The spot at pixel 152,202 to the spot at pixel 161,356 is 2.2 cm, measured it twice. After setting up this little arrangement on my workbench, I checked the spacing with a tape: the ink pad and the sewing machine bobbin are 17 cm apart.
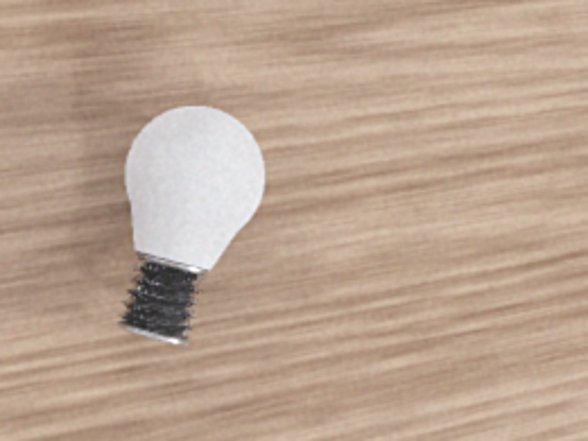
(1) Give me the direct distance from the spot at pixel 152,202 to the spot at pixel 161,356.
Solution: 2.2 cm
